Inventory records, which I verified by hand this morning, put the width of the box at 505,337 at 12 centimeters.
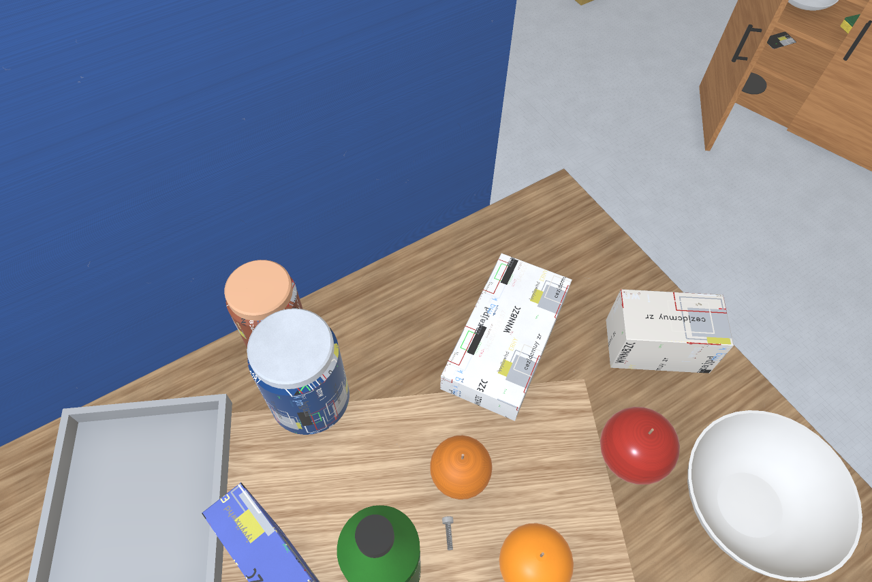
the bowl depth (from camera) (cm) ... 91
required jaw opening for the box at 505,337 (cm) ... 12
